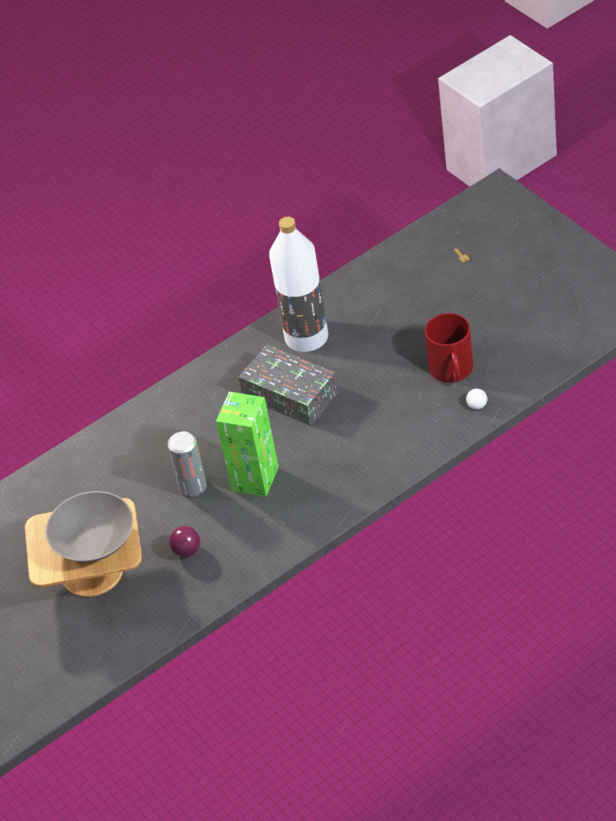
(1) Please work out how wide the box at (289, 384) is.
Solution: The box at (289, 384) measures 0.4 feet across.
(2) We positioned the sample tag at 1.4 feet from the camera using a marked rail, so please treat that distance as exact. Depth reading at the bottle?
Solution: The z-distance from the camera to the bottle is 13.2 feet.
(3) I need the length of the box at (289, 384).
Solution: The span of the box at (289, 384) along its longest direction is 0.6 feet.
